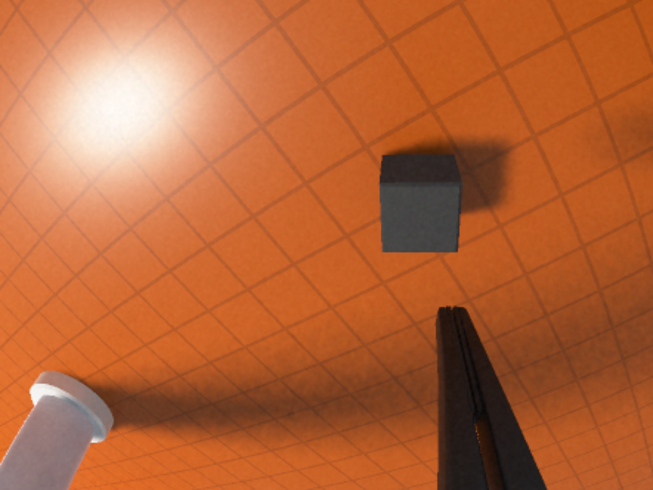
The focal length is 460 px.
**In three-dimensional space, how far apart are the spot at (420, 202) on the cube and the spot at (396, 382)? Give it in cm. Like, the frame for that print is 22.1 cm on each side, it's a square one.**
16.3

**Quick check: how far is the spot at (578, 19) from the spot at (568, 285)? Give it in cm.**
15.2

